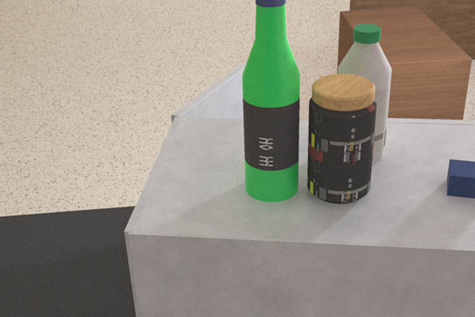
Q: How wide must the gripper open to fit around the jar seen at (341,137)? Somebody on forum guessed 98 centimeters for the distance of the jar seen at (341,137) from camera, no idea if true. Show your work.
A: Distance from the camera ≈ 71.5 cm
Edge pixels: (308, 138), (373, 139)
Size in pixels = √((373 − 308)² + (139 − 138)²) = 65 px
Focal length ≈ 680 px
Real size = distance from the camera × size in pixels / focal length = 71.5 × 65 / 680 = 6.8 cm
